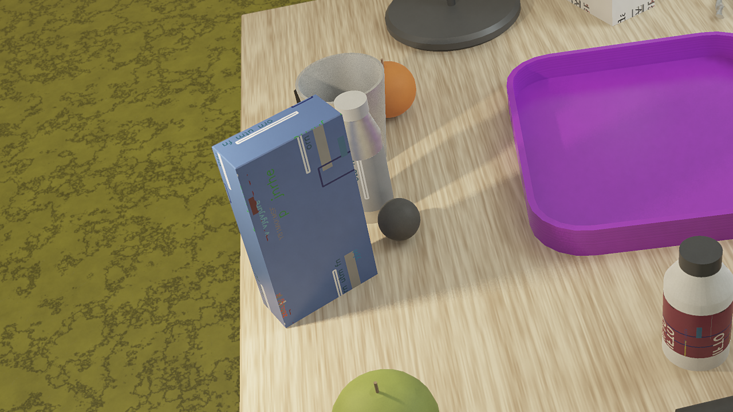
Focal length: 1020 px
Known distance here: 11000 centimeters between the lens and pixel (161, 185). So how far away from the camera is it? That 11000 centimeters doesn't fit this picture. I'd estimate 232.5 centimeters.
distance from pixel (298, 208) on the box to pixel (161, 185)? 155.3 centimeters
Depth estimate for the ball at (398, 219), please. 92.3 centimeters
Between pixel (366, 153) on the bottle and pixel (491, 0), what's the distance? 39.3 centimeters
